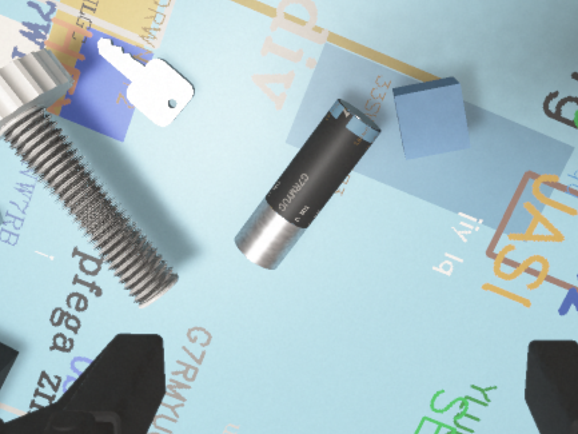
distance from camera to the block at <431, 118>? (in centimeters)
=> 26.3cm.
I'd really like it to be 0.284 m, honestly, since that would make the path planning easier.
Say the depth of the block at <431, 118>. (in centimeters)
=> 26.3cm, roughly.
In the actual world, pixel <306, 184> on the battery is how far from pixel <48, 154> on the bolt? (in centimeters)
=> Estimated: 9.5cm.
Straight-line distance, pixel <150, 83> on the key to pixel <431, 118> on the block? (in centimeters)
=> They're about 11.1cm apart.
